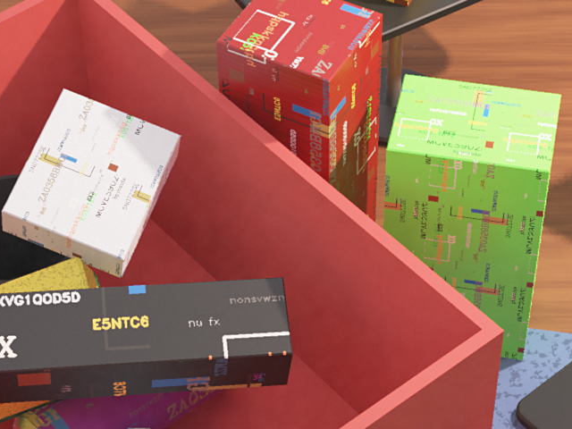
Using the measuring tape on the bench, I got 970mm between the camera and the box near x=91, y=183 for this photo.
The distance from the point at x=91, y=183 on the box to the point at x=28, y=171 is 37mm.
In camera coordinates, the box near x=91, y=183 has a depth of 970mm.
